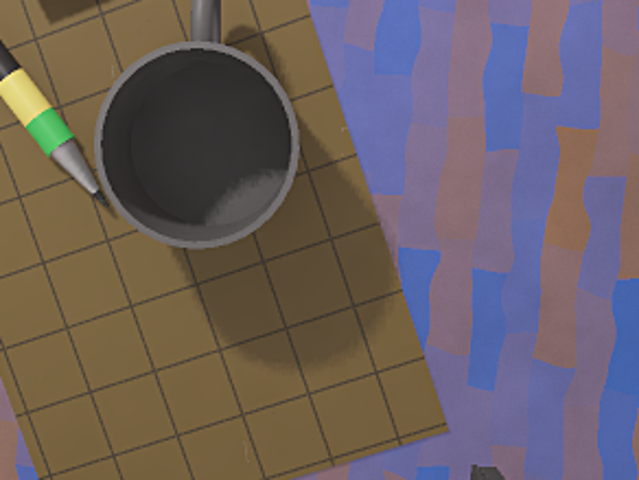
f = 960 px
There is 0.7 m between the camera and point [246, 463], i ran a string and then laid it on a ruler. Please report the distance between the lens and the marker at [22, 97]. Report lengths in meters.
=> 0.644 m
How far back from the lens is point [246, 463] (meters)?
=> 0.7 m
